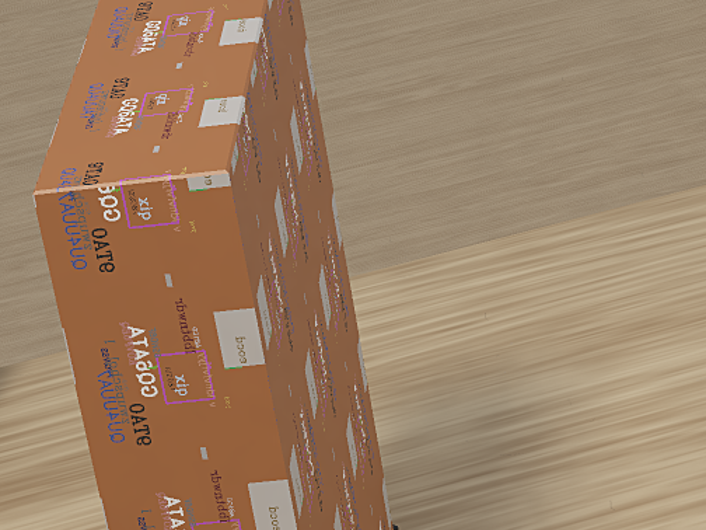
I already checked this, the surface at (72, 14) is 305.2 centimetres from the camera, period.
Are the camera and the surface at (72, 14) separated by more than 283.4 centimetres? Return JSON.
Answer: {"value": true}
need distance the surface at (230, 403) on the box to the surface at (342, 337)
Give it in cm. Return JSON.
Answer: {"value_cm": 12.8}
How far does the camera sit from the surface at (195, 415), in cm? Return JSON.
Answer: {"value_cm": 74.2}
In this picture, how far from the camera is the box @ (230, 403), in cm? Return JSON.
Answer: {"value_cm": 74}
